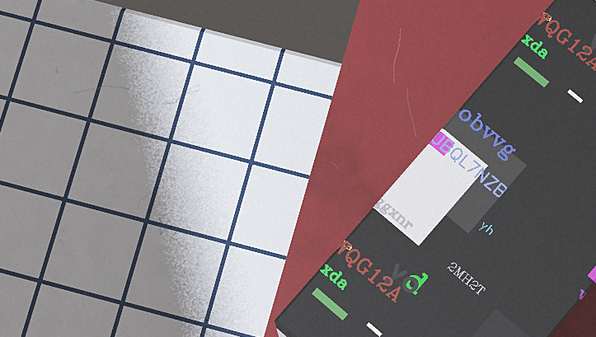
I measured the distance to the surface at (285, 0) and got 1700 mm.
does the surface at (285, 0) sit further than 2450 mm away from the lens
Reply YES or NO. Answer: NO
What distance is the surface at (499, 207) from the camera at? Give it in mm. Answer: 542 mm
